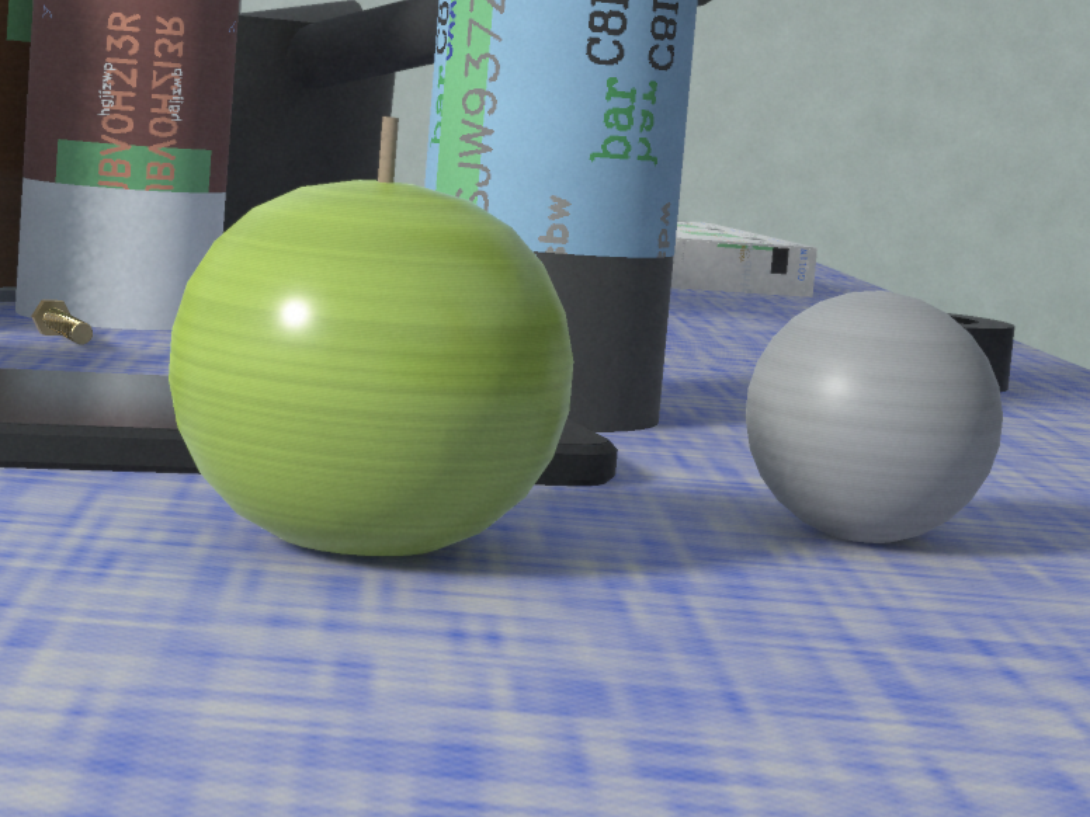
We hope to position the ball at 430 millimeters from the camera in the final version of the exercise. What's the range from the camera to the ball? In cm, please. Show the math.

Actual size ≈ 4.3 cm
Edge pixels: (783, 327), (963, 506)
Size in pixels = √((963 − 783)² + (506 − 327)²) = 254 px
Focal length ≈ 2140 px
Depth = focal length × actual size / size in pixels = 2140 × 4.3 / 254 = 36.2 cm
